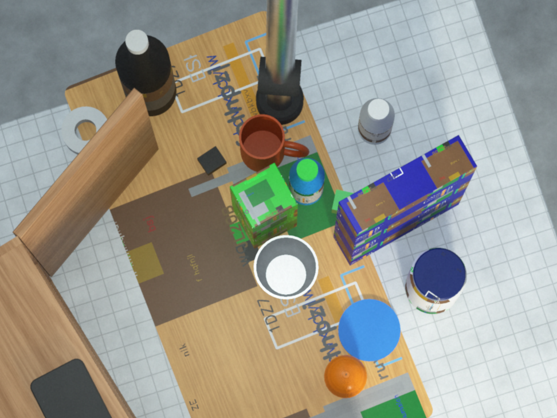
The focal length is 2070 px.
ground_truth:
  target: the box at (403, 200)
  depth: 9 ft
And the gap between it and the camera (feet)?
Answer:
9 ft.
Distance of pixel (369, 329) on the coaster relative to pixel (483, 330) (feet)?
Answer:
0.5 ft.
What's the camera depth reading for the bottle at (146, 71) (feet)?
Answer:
9.4 ft.
